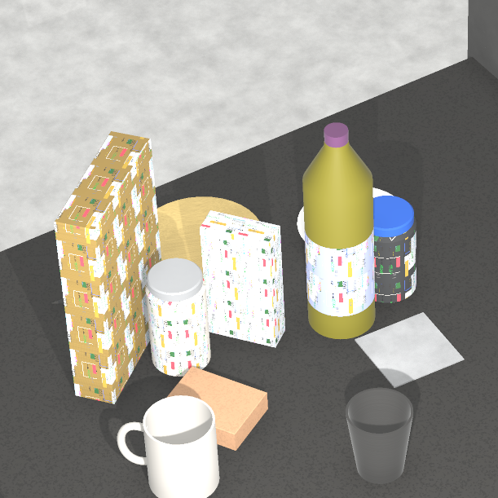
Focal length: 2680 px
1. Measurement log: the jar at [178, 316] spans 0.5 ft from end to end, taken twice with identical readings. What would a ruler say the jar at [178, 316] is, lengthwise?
0.5 ft
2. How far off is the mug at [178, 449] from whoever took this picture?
10.3 ft
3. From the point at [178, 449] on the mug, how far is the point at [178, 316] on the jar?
0.7 ft
